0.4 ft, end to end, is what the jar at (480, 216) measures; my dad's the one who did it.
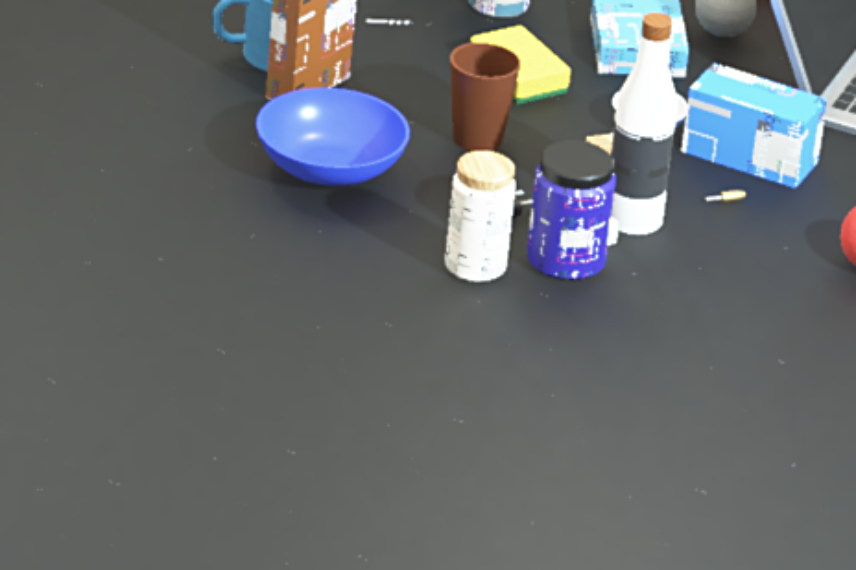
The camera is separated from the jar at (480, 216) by 13.5 ft.
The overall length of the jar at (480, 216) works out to 0.4 ft.
